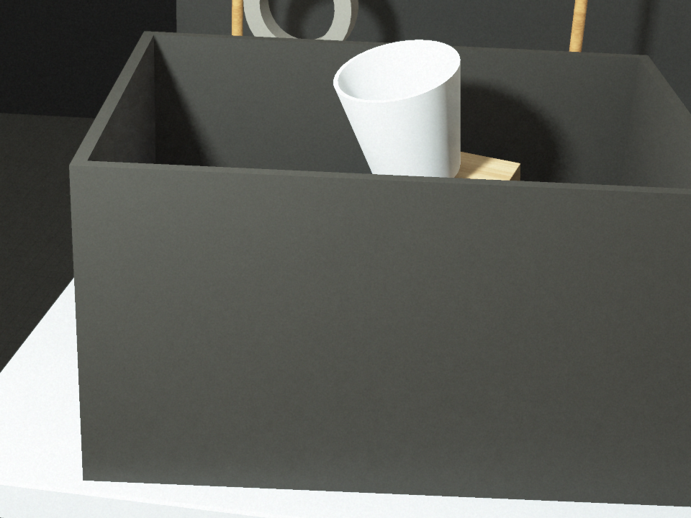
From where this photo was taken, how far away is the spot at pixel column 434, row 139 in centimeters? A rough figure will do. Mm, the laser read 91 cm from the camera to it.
91 cm
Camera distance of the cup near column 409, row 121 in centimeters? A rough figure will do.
89 cm
